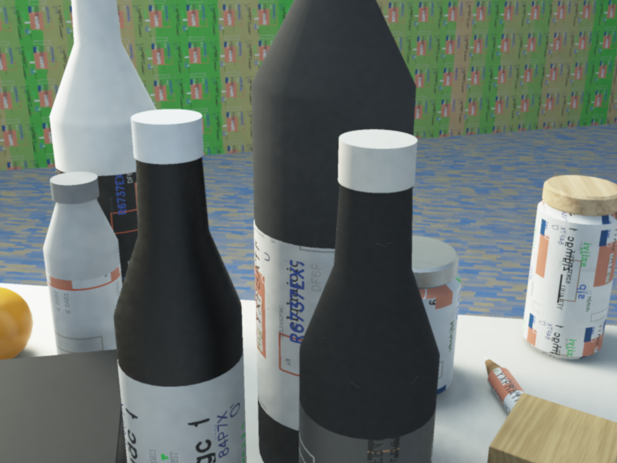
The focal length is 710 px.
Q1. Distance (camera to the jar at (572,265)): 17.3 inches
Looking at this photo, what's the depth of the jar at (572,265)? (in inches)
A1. From what you told me, 17.3 inches.

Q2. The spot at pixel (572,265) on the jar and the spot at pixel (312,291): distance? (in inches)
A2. It comes to 8.1 inches.

